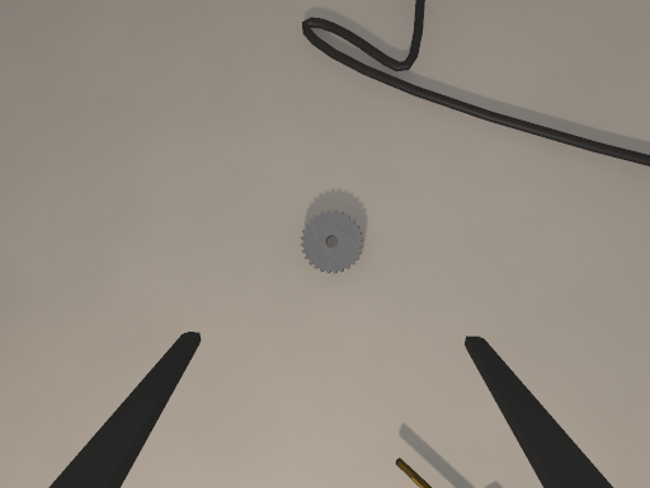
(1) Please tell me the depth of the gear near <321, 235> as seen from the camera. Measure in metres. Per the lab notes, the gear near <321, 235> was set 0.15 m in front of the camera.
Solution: 0.15 m
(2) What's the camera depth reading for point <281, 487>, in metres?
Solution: 0.151 m
